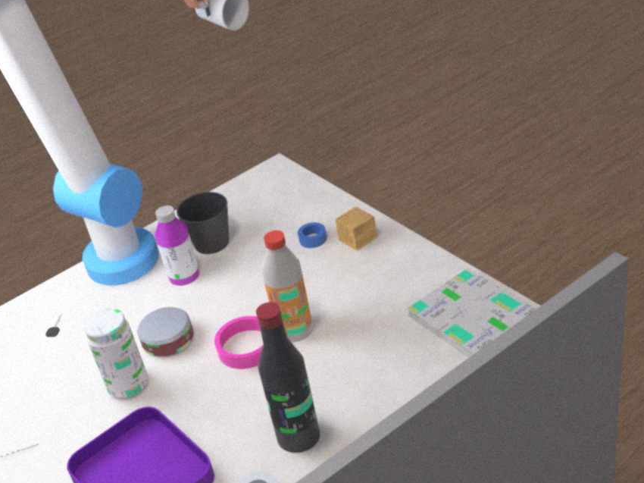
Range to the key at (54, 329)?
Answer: 152.4 centimeters
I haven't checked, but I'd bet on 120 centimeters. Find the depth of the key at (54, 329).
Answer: 152.4 centimeters
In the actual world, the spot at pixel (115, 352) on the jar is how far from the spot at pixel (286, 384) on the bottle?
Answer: 28.9 centimeters
